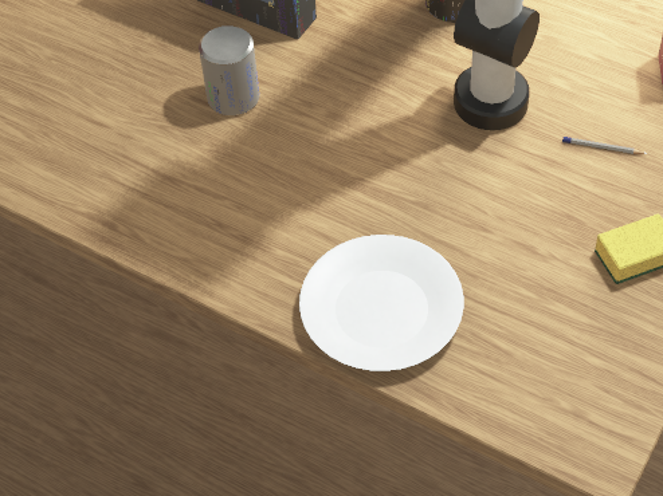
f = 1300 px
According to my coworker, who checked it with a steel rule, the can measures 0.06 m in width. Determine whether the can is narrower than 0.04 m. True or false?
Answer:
false
